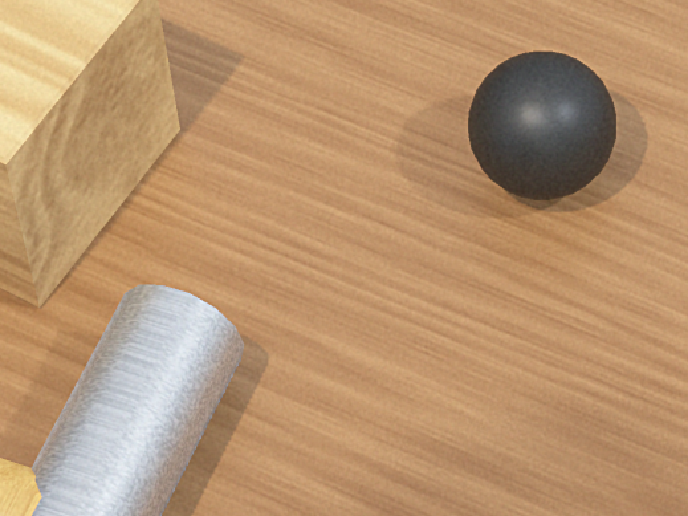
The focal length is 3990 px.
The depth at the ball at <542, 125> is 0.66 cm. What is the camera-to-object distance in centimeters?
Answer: I think there's been a mix-up: it looks like 81 cm, not 0.66 cm.
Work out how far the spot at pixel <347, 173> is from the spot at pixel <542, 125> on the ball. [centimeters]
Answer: About 5.1 cm
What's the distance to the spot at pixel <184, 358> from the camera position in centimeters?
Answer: About 78.8 cm
